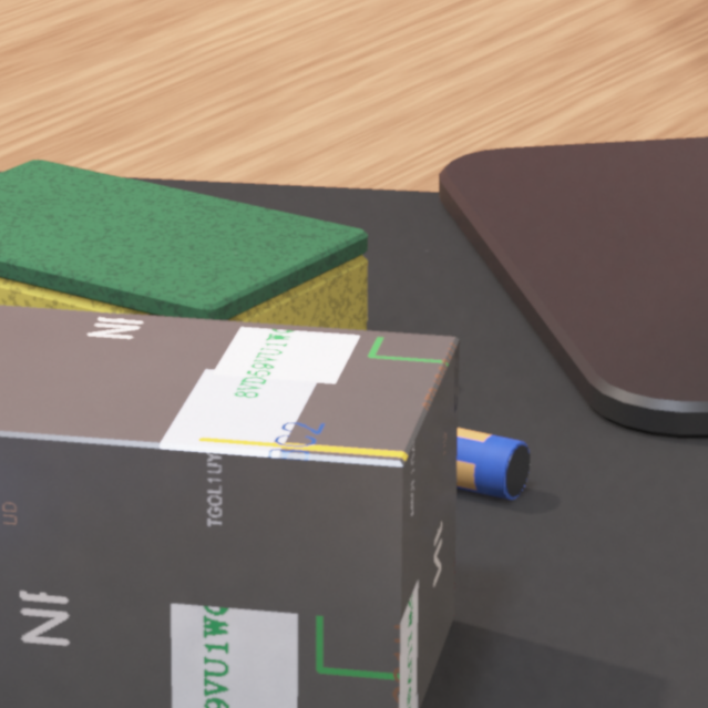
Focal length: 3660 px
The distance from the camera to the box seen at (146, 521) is 737 mm.
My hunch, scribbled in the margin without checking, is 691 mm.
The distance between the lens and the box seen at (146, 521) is 737 mm.
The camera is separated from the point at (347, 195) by 1100 mm.
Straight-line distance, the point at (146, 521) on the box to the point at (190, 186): 379 mm.
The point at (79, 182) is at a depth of 984 mm.
